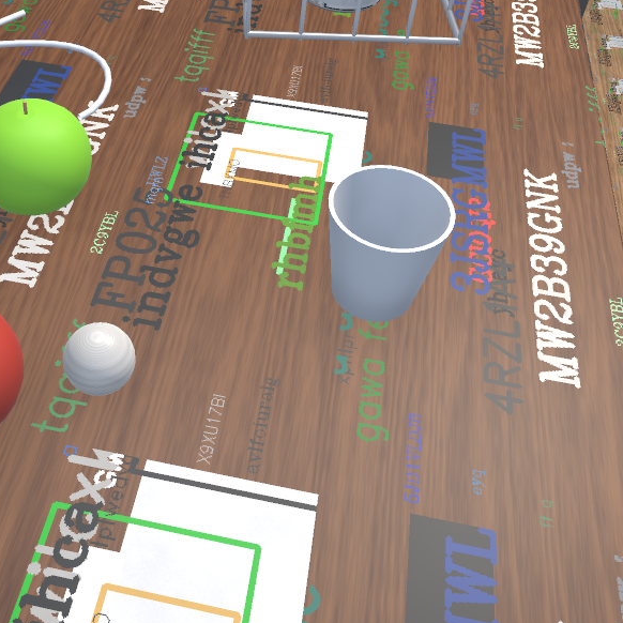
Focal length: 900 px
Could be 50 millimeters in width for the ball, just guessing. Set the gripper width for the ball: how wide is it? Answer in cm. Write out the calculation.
Depth ≈ 52.1 cm
Opposite edges: (63, 359), (134, 359)
Apparent span = 134 - 63 = 71 px
Real span = depth · apparent span / focal length = 52.1 · 71 / 900 = 4.1 cm
